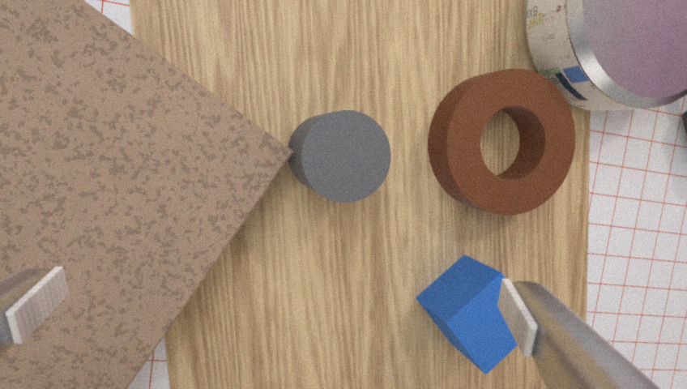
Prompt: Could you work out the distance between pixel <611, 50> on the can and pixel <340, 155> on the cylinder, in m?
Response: It's about 0.121 m.

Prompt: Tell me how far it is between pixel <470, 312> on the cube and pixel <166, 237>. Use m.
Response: Approximately 0.123 m.

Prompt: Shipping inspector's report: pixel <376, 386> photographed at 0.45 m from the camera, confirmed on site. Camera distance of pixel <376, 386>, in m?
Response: That's 0.45 m.

